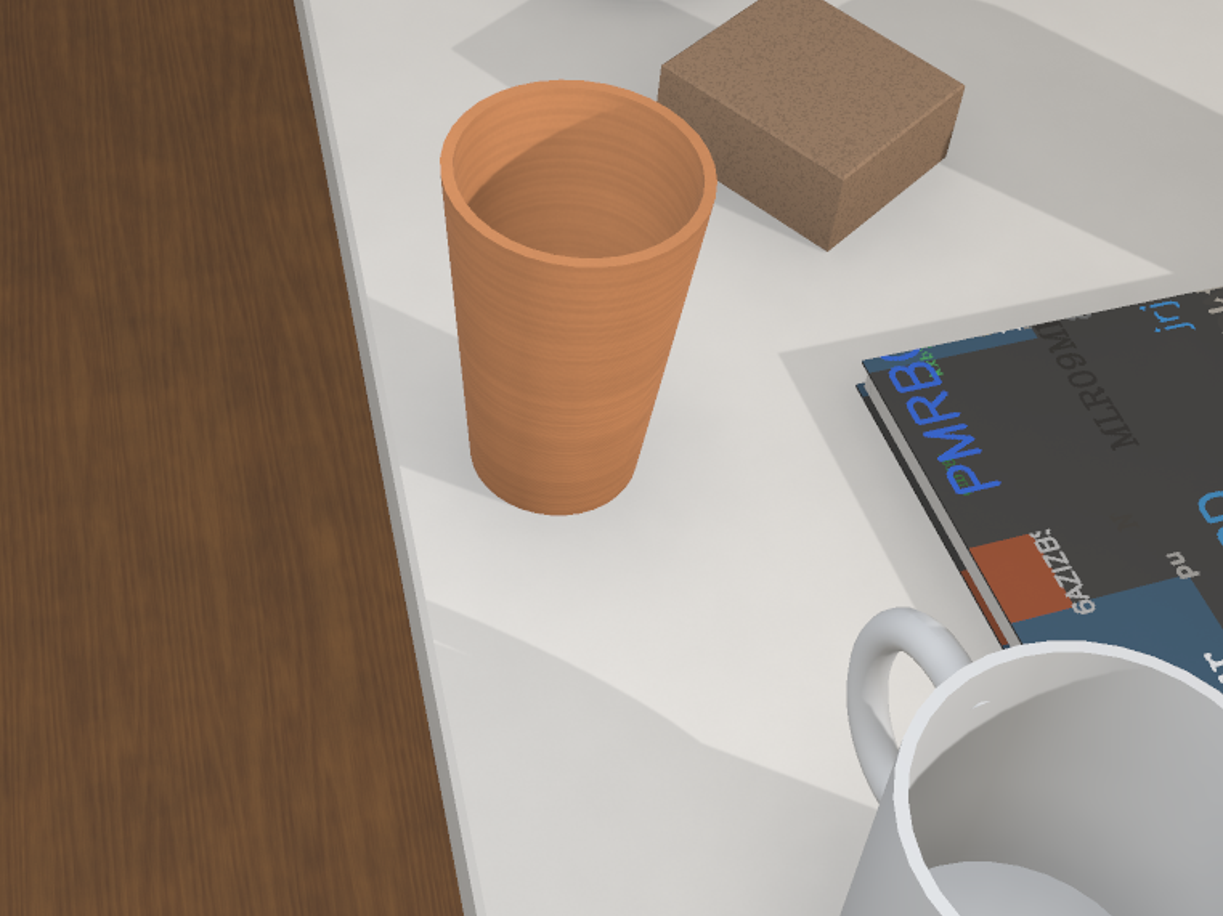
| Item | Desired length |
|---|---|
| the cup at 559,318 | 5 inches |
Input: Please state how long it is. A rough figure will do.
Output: approx. 4 inches
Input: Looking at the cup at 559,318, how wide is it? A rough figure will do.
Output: approx. 2 inches
